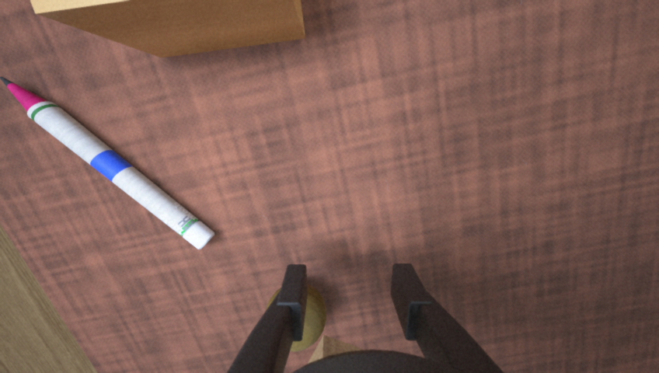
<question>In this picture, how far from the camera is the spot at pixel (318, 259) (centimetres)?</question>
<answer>17.2 cm</answer>
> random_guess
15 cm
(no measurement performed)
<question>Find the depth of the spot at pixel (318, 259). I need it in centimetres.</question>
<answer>17.2 cm</answer>
